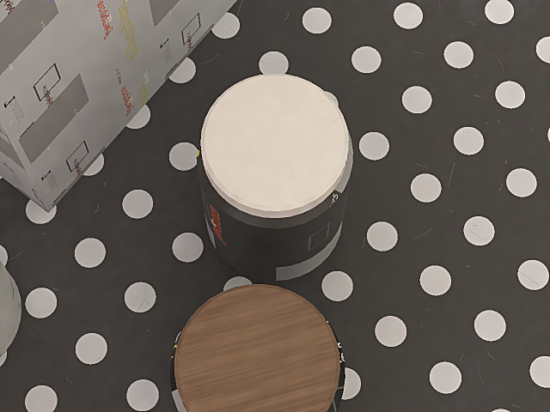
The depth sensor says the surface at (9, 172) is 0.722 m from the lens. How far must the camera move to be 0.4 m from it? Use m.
0.322 m.
